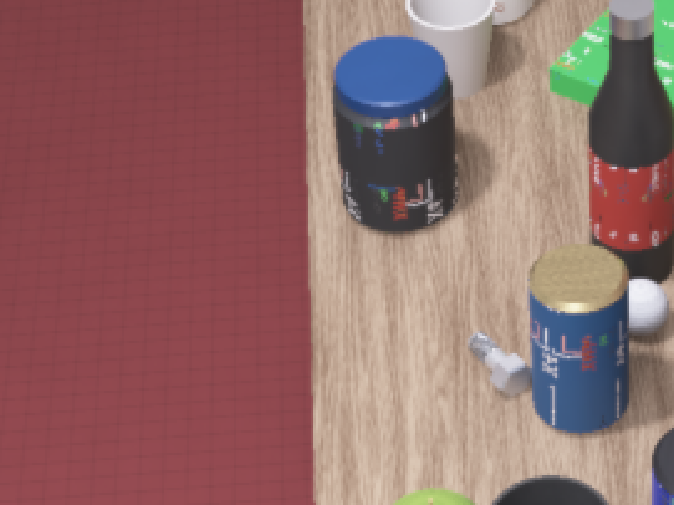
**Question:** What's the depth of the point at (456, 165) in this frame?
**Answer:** 194 cm, roughly.

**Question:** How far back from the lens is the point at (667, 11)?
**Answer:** It's about 208 cm away.

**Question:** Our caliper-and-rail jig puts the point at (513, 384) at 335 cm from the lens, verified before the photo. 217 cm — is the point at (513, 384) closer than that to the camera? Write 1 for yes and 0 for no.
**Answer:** 0

